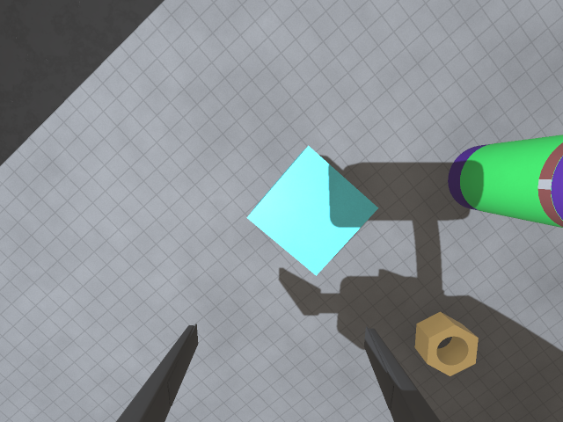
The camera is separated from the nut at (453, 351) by 9 inches.
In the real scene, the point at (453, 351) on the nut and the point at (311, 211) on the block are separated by 7 inches, point to point.
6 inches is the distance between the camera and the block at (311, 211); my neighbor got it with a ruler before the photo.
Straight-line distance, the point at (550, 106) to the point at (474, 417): 10 inches.
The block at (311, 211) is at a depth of 6 inches.
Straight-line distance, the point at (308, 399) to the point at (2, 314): 10 inches.
